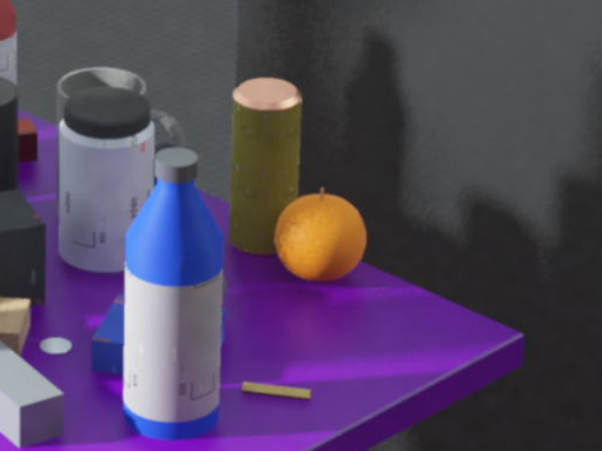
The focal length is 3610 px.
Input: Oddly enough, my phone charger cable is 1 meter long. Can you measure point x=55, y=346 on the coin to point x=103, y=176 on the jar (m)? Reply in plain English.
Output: As the crow flies, point x=55, y=346 on the coin to point x=103, y=176 on the jar is 0.15 meters.
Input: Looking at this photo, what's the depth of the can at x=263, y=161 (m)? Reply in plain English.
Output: The depth of the can at x=263, y=161 is 2.8 meters.
